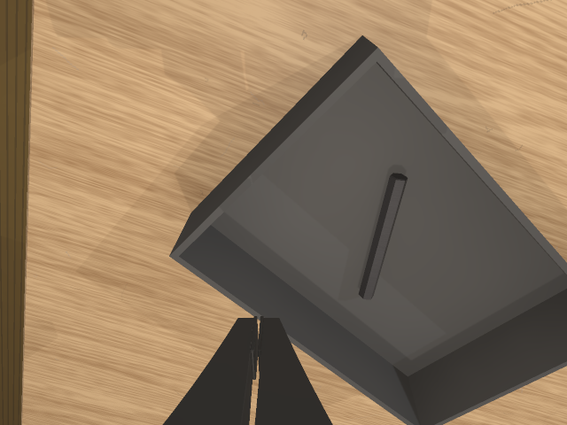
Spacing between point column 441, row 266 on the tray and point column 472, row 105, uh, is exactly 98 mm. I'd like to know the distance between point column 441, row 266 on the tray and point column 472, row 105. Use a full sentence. Between point column 441, row 266 on the tray and point column 472, row 105, the distance is 98 mm.
